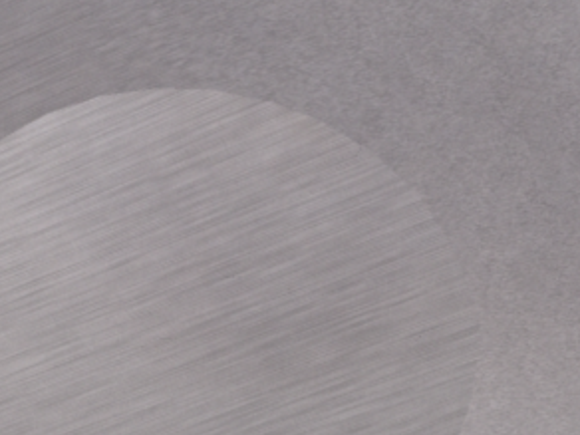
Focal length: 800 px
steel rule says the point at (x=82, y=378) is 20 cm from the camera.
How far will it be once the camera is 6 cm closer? 14 cm
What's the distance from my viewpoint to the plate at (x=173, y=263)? 18.8 cm
